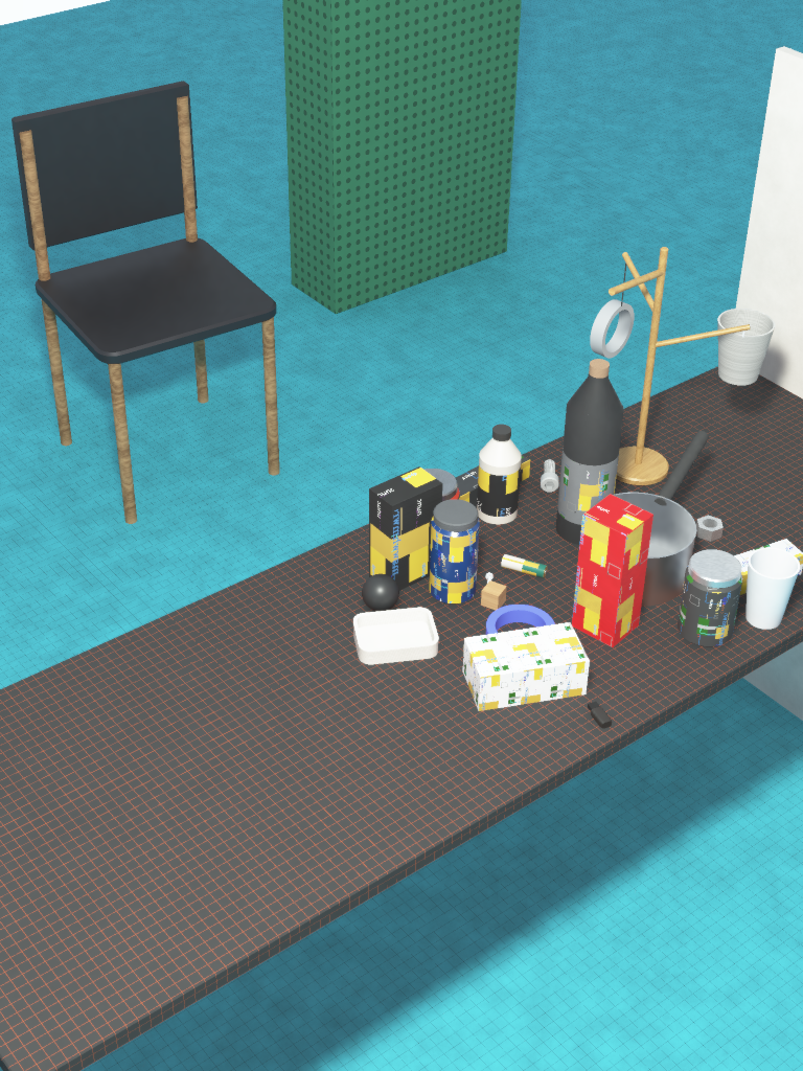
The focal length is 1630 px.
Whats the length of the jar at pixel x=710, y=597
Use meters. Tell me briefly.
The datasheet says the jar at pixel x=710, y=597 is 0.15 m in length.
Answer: The stated value is 0.15 m.
